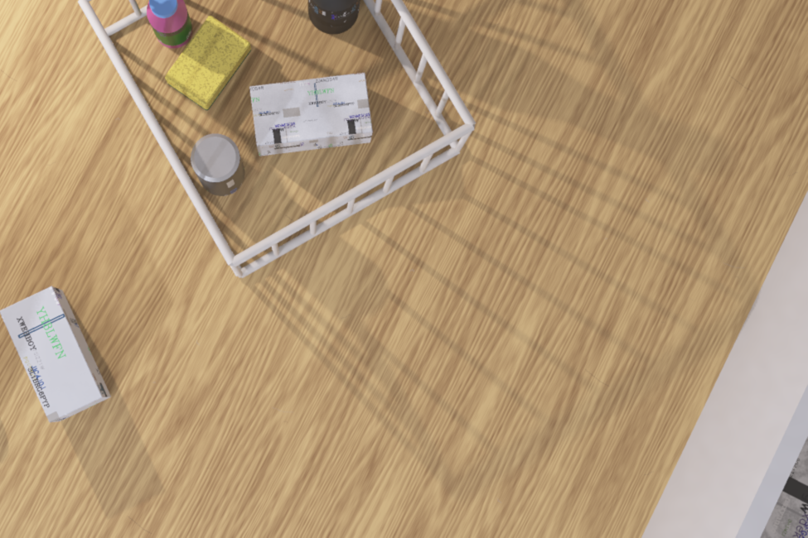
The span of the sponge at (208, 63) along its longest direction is 0.09 meters.
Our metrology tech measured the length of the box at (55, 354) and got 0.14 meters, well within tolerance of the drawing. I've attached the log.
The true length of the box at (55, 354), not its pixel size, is 0.14 meters.
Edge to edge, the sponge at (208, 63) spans 0.06 meters.
